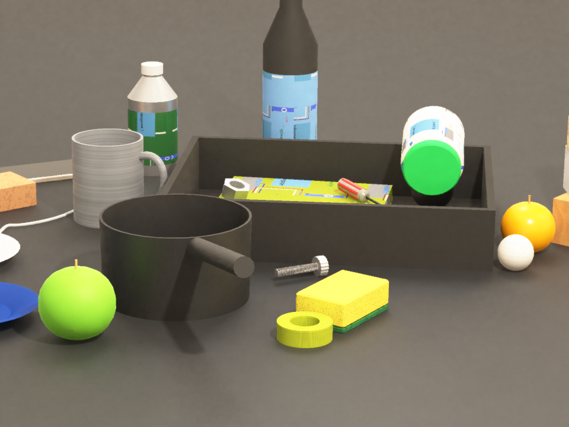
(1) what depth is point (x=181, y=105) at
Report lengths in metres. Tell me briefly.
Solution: Looks like 2.86 m.
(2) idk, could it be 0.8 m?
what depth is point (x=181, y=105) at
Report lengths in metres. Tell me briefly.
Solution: 2.86 m from the camera.
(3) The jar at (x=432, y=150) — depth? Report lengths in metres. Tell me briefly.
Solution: Around 2.18 m.
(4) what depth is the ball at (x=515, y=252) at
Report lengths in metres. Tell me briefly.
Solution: Somewhere near 2.06 m.
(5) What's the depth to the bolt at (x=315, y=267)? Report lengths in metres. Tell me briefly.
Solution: Approximately 2.05 m.
